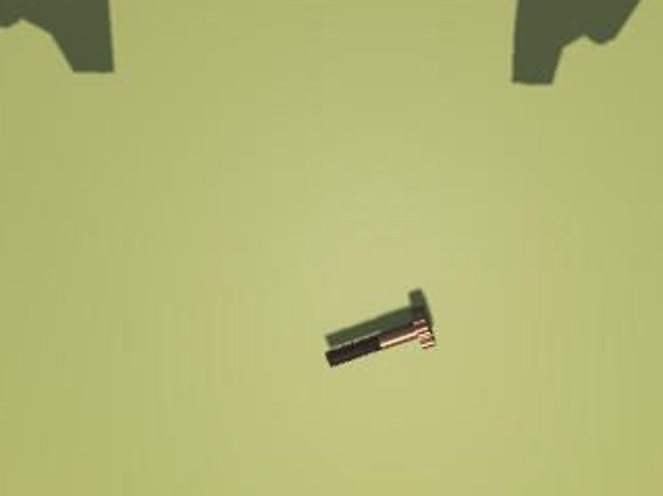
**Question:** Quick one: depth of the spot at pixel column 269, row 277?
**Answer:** 11 in

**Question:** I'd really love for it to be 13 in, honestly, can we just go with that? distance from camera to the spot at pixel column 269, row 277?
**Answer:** 11 in

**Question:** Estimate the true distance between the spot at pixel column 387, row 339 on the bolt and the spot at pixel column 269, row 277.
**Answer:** 2 in

